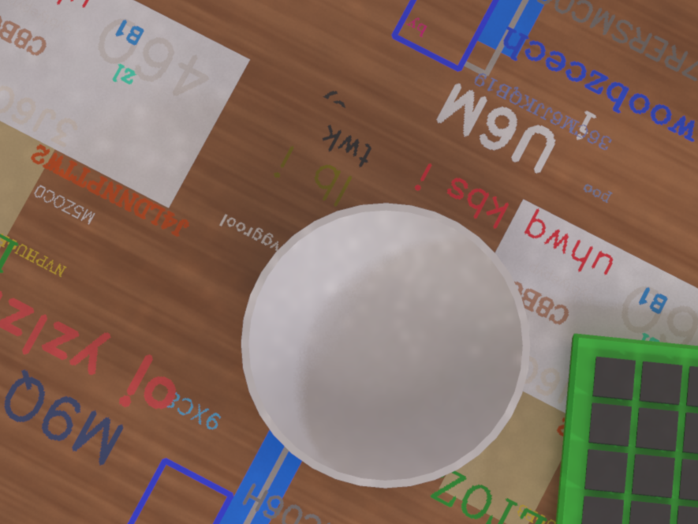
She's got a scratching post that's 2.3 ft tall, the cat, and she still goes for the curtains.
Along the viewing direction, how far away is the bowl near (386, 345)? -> 4.4 ft
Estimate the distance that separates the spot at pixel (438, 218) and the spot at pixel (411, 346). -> 0.2 ft
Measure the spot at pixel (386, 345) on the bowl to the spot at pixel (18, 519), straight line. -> 0.5 ft
